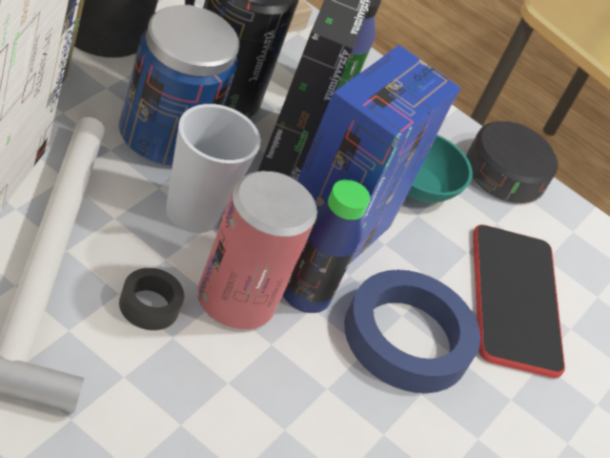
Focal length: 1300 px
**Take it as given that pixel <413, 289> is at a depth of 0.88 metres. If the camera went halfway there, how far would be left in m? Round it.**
0.44 metres

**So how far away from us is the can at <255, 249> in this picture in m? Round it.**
0.77 metres

